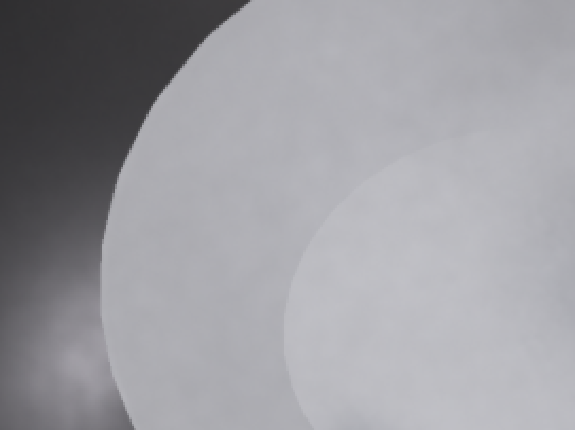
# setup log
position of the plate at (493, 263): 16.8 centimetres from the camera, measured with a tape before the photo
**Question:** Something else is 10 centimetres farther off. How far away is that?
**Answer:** 26.8 centimetres

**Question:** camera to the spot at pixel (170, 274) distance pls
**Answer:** Around 18.1 centimetres

